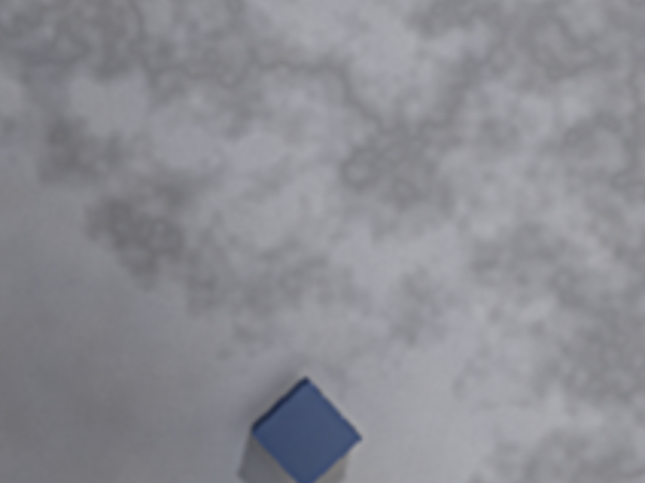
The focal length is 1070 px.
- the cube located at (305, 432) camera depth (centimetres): 25.5
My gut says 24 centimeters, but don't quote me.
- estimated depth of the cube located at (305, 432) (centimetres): 25.5
